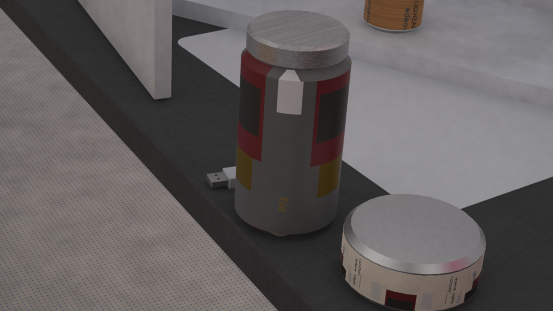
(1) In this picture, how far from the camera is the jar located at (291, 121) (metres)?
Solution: 0.625
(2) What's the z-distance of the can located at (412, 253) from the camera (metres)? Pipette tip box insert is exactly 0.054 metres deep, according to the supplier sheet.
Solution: 0.6
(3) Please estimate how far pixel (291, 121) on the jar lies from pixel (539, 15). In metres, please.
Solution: 0.465
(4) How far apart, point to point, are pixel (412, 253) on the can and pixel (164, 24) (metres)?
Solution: 0.303
